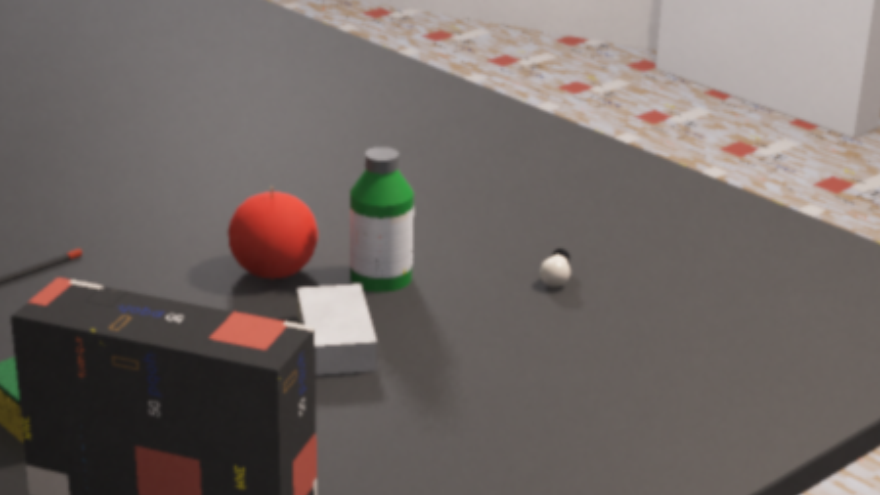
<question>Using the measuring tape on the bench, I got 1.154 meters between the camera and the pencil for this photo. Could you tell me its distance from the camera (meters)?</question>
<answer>1.154 meters</answer>
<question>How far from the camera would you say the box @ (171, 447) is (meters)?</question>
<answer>0.789 meters</answer>
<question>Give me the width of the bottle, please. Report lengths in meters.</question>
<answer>0.043 meters</answer>
